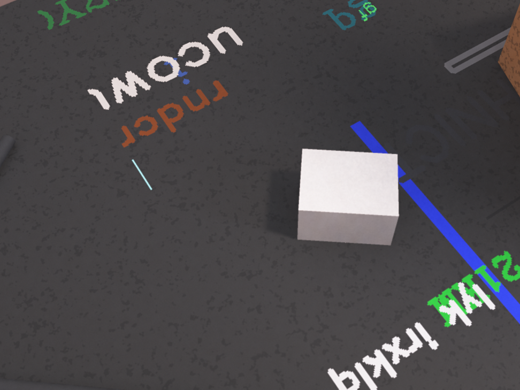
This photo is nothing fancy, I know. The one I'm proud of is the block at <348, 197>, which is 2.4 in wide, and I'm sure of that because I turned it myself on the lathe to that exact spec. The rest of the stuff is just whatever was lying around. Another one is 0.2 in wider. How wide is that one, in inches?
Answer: 2.6
